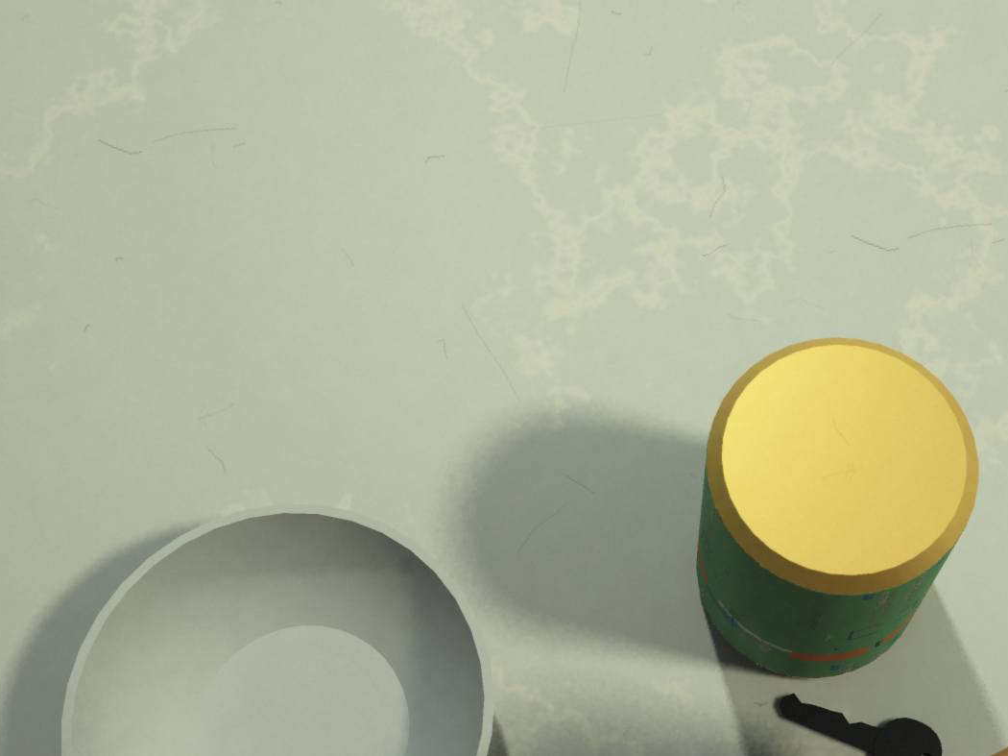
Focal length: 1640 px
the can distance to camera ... 43.7 centimetres
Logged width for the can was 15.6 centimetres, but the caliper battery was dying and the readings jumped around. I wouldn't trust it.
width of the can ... 7.1 centimetres
